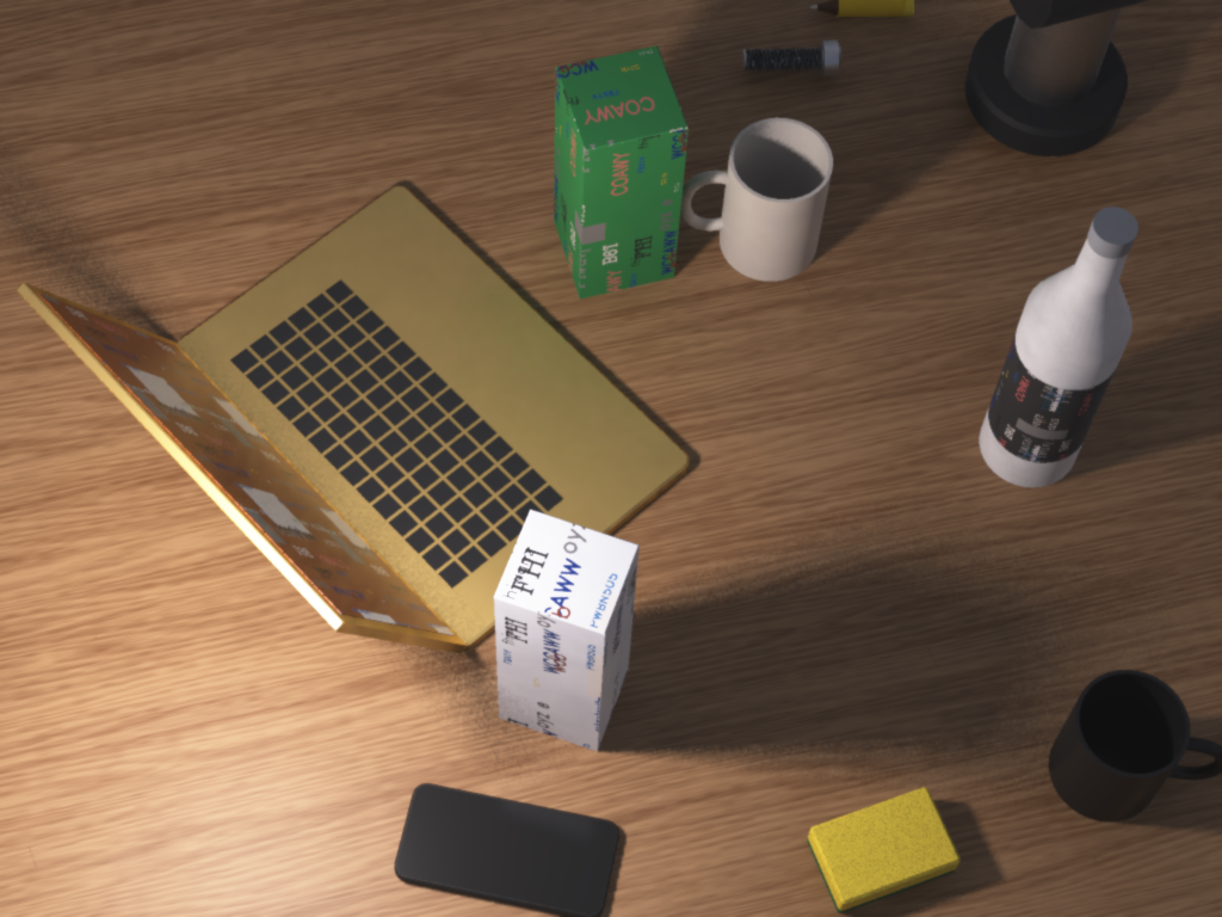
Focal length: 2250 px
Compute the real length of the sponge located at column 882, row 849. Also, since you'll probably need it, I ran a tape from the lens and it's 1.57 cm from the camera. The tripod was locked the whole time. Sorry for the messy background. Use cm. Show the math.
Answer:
1.57 cm can't be right, so I'll go by the picture.
Distance from the camera ≈ 156.6 cm
Endpoints: (821, 872), (944, 827)
Size in pixels = √((944 − 821)² + (872 − 827)²) = 131 px
Real size = distance from the camera × size in pixels ÷ focal length = 156.6 × 131 ÷ 2250 = 9.1 cm
